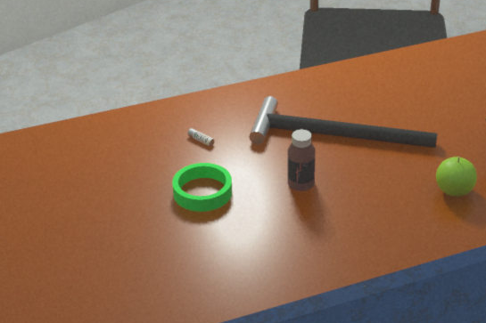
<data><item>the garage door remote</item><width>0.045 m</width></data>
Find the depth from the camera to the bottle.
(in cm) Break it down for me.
True size ≈ 4.2 cm
Edge pixels: (288, 160), (315, 160)
Apparent size = 315 − 288 = 27 px
Focal length ≈ 950 px
Depth = focal length × true size ÷ apparent size = 950 × 4.2 ÷ 27 = 147.8 cm
